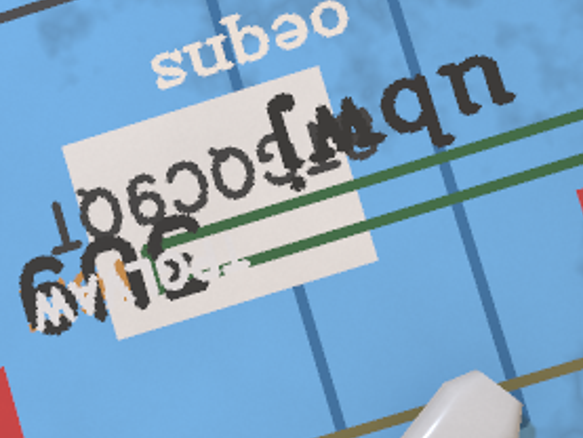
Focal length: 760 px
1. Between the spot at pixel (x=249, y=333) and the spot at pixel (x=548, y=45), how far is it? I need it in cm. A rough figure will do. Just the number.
9
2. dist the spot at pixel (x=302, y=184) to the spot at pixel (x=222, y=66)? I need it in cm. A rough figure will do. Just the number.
3
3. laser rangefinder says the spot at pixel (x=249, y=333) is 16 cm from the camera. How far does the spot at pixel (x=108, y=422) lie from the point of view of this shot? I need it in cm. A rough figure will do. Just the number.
16
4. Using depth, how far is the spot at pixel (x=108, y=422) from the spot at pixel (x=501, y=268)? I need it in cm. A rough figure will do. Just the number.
9
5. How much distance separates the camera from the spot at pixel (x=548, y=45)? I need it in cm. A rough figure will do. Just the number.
17
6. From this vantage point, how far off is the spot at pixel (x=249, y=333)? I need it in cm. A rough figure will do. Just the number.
16
